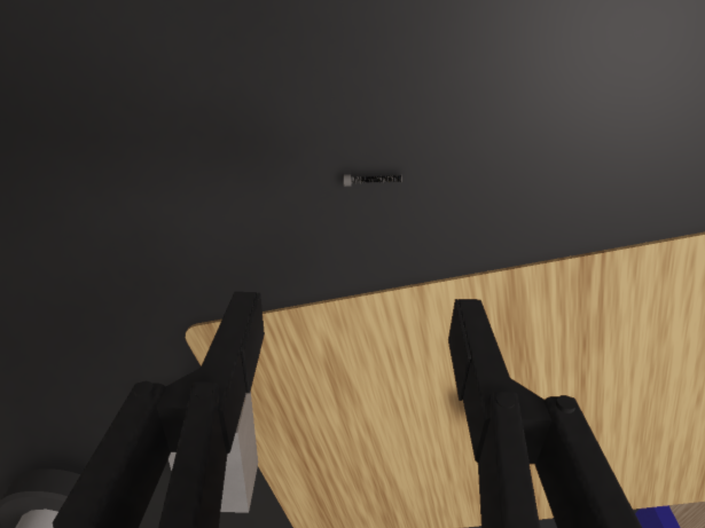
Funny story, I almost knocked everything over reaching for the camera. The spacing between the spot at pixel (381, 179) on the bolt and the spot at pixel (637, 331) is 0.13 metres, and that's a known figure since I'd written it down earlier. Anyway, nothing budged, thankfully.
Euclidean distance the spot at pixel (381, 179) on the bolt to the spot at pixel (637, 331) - 0.13 metres.
